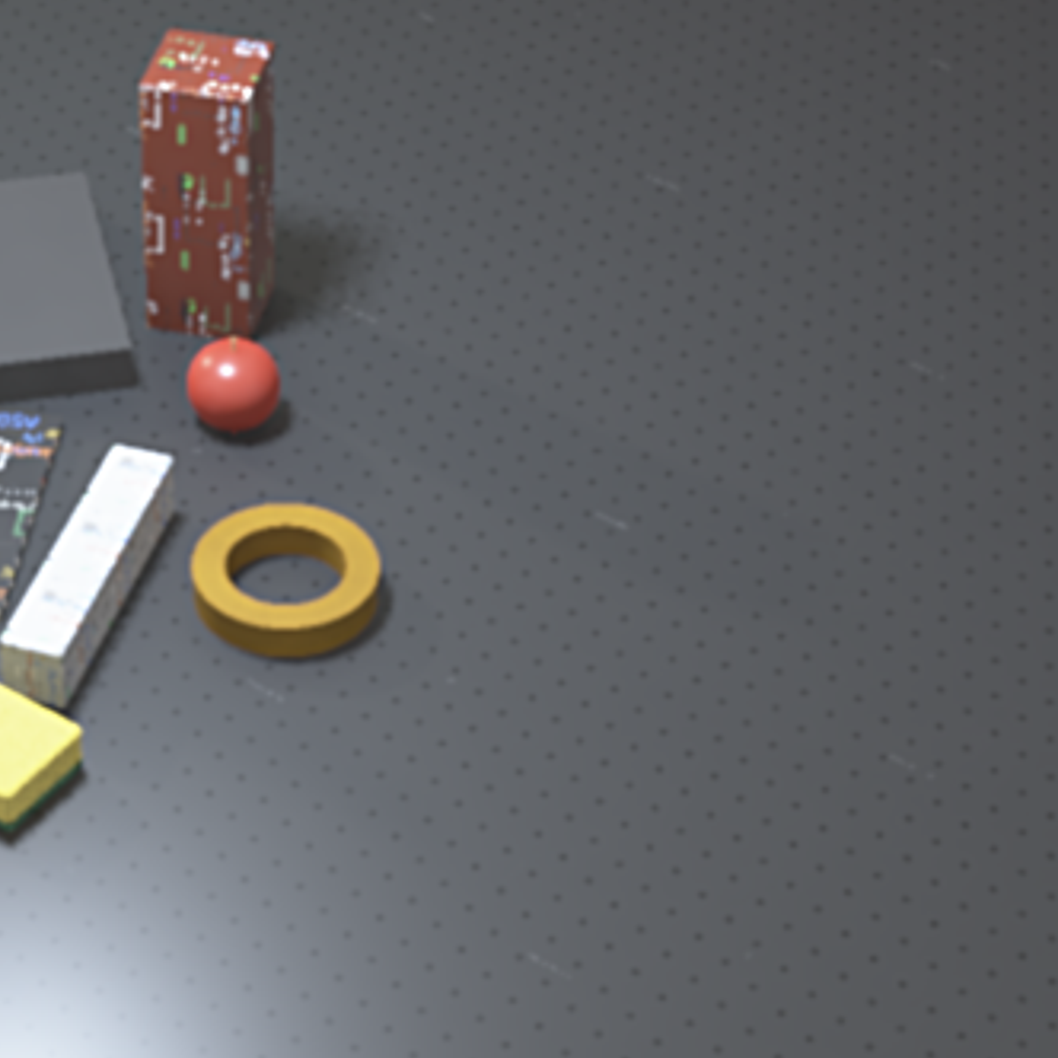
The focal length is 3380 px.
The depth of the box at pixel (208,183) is 2.22 meters.
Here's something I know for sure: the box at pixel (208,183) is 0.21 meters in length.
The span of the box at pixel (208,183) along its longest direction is 0.21 meters.
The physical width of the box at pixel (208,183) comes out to 0.09 meters.
